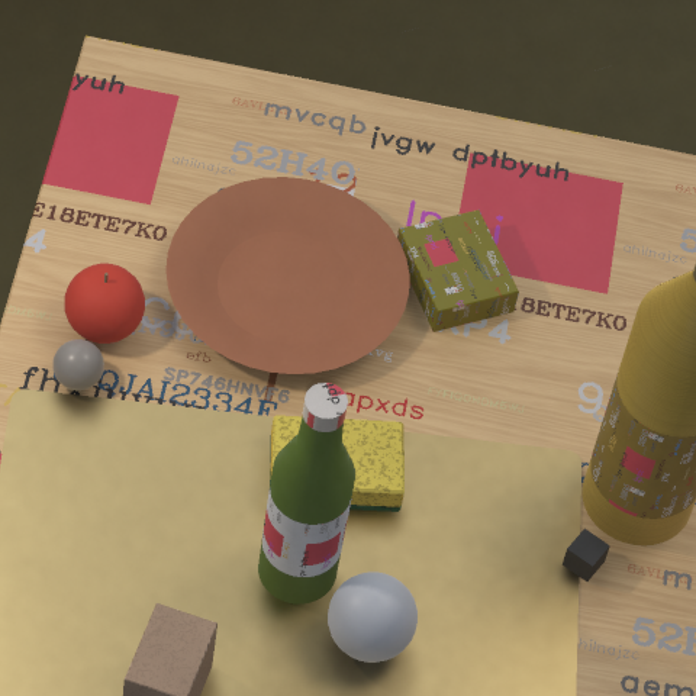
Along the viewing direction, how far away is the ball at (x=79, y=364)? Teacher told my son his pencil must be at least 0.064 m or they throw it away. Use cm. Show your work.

Physical size ≈ 3.9 cm
Endpoints: (52, 364), (103, 364)
Apparent size = 103 - 52 = 51 px
Focal length ≈ 2870 px
Distance from the camera = focal length × physical size / apparent size = 2870 × 3.9 / 51 = 219.5 cm
